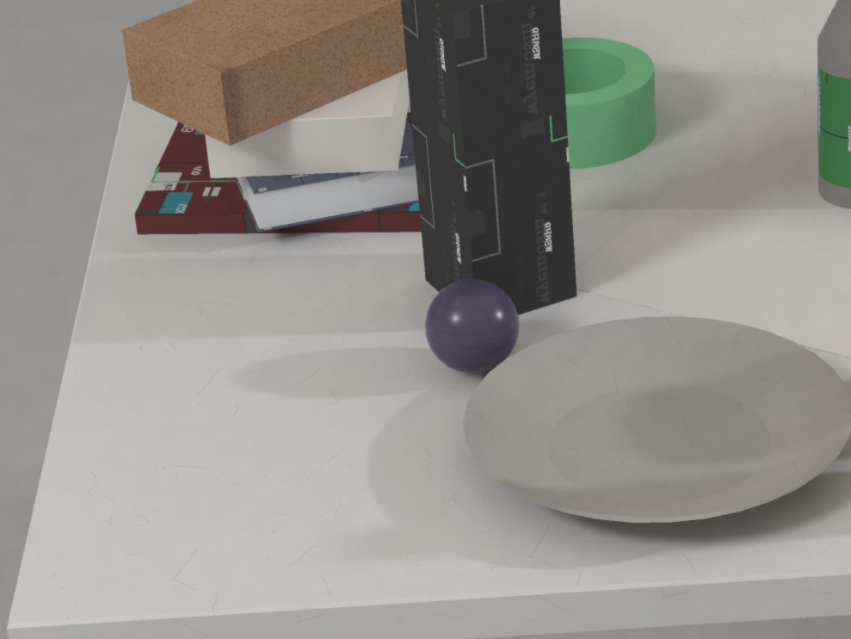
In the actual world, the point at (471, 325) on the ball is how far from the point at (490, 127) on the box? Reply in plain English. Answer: I get 12 centimetres.
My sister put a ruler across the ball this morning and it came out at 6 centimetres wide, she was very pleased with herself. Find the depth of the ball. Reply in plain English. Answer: The depth is 171 centimetres.
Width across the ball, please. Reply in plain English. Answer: From what you told me, 6 centimetres.
